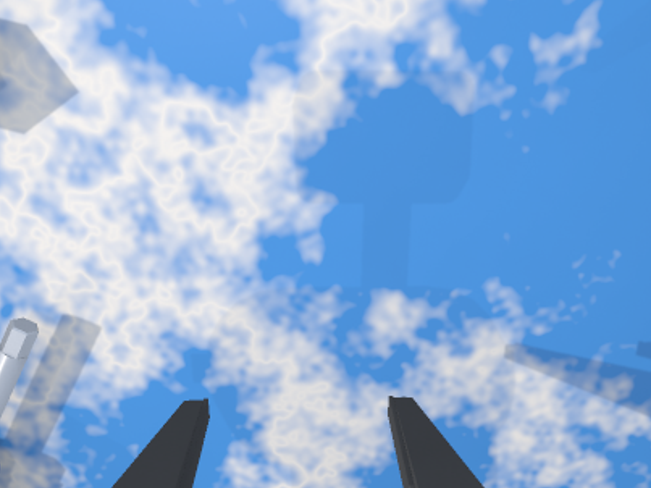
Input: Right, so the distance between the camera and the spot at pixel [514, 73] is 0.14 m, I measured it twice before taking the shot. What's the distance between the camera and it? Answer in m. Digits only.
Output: 0.14
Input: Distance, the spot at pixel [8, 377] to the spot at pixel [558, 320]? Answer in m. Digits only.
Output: 0.136
